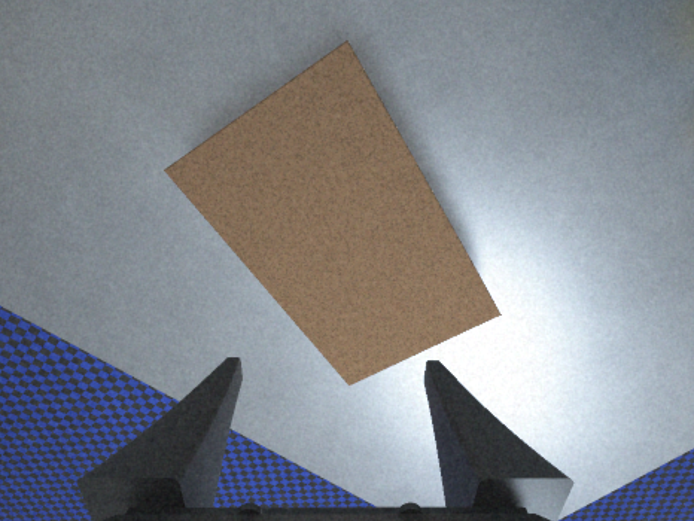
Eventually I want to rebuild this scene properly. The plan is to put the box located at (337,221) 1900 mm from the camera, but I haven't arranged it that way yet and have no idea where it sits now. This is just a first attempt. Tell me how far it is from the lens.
239 mm.
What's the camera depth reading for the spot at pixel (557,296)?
313 mm.
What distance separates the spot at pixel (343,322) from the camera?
274 mm.
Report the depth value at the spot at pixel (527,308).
318 mm.
